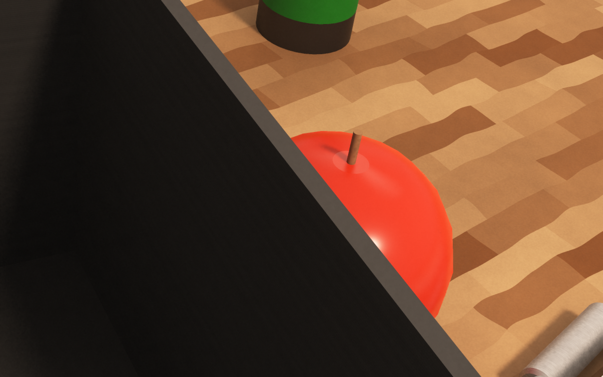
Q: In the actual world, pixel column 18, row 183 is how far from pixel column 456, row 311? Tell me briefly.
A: Just about 14.4 cm.
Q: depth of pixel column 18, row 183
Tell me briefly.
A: Close to 31.1 cm.
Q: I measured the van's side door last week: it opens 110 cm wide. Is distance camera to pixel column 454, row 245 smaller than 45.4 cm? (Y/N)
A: Y.
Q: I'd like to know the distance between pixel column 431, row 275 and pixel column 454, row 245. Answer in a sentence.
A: My estimate is 8.8 cm.
